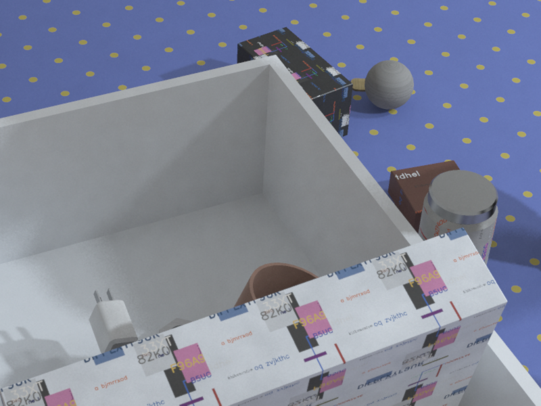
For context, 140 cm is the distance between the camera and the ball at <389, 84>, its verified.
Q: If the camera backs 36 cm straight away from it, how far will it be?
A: That comes to 176 cm.
